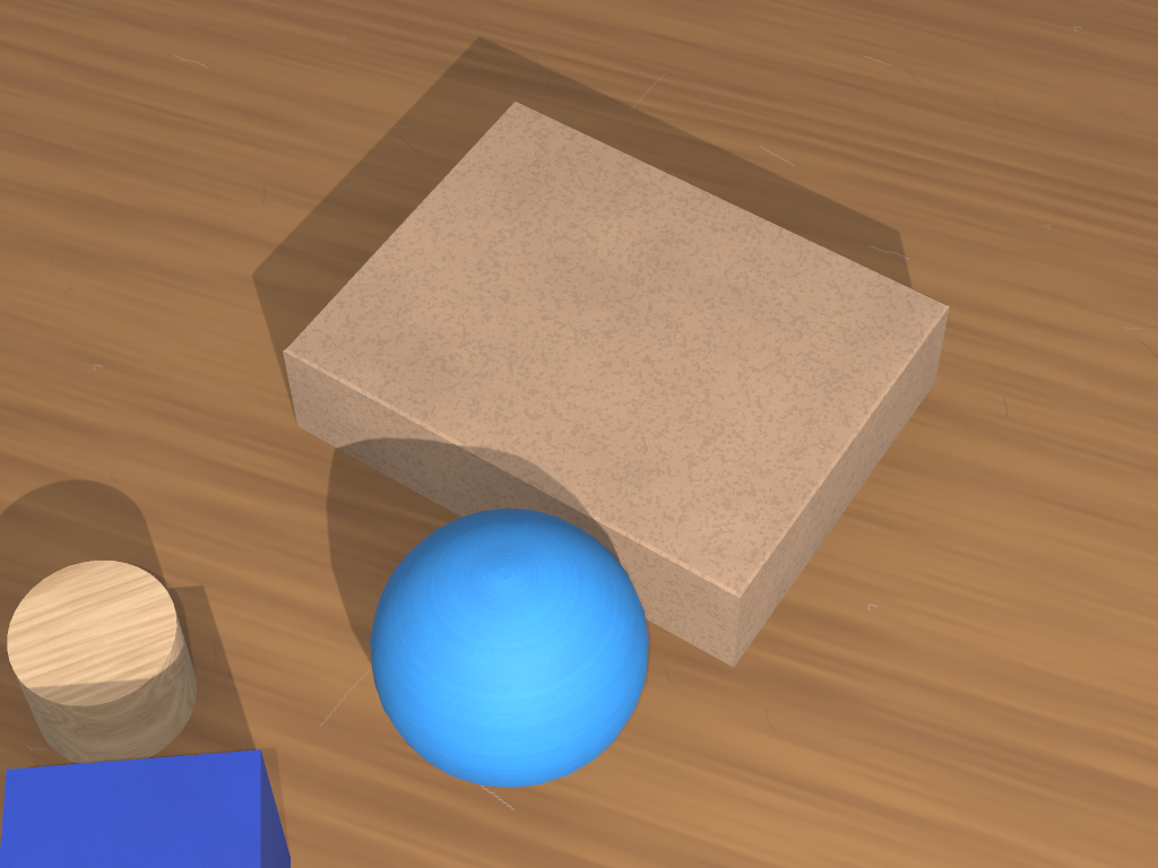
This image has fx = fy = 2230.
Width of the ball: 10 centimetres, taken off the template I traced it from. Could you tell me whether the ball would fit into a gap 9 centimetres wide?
no
